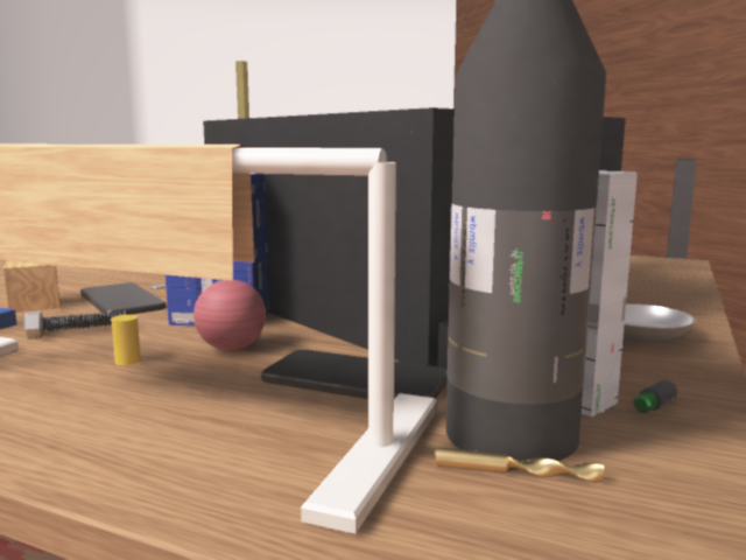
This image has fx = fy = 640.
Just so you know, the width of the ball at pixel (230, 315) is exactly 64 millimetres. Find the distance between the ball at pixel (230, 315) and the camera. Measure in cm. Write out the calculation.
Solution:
Real span = 6.4 cm, as given
Endpoints: (204, 340), (255, 290)
Apparent span = √((255 − 204)² + (340 − 290)²) = 71 px
Depth = focal length × real span / apparent span = 640 × 6.4 / 71 = 57.7 cm
